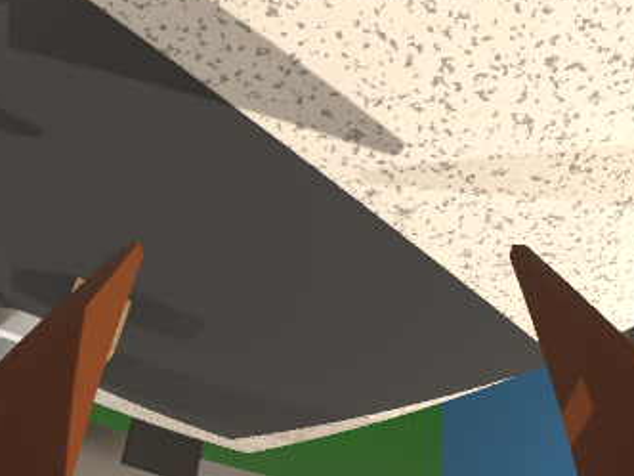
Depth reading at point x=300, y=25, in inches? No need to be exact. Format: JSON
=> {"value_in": 4}
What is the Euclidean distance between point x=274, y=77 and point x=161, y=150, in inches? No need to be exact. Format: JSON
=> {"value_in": 2}
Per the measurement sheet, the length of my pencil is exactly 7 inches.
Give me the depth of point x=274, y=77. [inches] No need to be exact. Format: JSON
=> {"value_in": 5}
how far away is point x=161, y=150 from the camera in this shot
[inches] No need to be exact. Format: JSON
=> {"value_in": 6}
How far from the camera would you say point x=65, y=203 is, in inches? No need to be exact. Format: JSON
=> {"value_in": 7}
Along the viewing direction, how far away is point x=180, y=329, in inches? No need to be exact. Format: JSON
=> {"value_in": 10}
